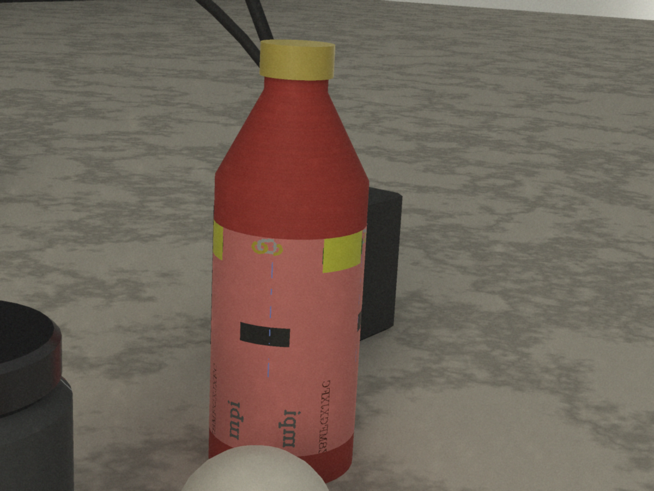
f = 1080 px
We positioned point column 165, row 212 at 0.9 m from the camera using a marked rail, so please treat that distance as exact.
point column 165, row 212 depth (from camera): 0.9 m
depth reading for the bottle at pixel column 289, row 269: 0.426 m
